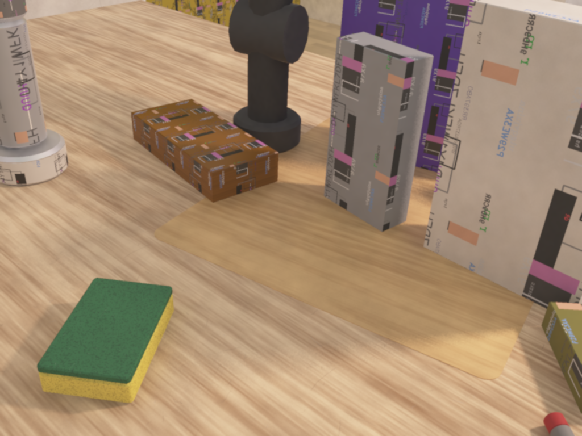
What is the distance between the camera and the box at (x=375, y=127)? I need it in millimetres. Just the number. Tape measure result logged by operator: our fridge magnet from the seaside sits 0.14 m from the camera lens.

579

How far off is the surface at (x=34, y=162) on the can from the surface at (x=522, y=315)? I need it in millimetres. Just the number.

507

